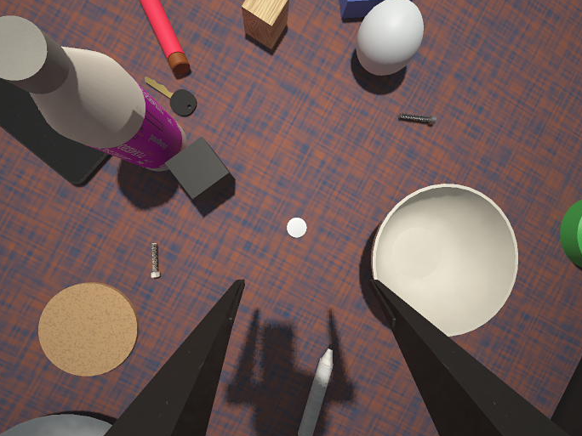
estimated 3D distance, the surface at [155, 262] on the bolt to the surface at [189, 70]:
21.1 cm
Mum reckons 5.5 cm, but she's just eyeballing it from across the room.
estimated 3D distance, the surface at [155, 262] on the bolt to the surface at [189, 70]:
21.1 cm
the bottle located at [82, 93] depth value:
13.7 cm
